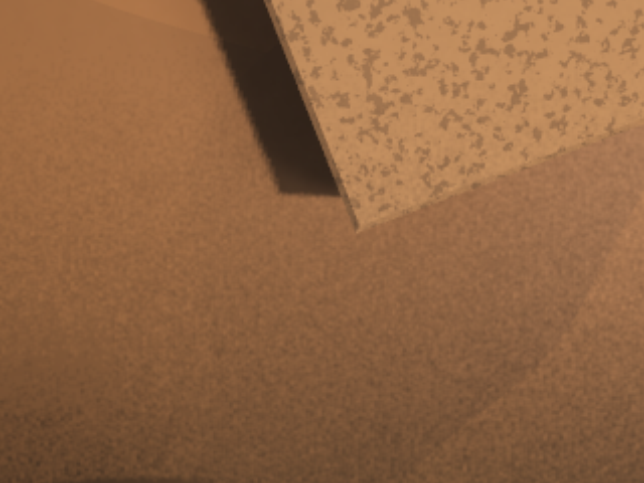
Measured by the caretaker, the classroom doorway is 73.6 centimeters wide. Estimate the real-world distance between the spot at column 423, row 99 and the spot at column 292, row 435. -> ~5.8 centimeters
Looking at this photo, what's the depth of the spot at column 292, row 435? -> Roughly 16.2 centimeters.
